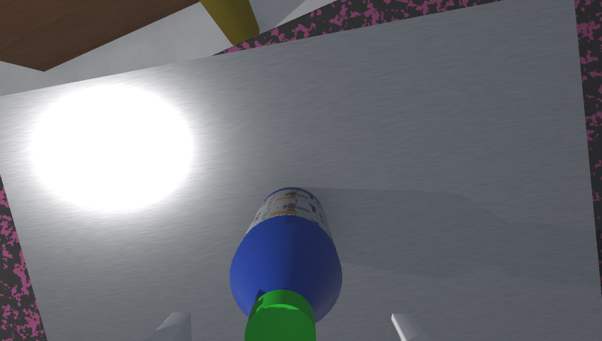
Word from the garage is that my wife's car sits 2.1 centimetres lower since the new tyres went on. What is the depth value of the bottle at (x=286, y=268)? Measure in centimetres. about 16.6 centimetres
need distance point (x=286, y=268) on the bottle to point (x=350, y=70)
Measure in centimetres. about 21.5 centimetres
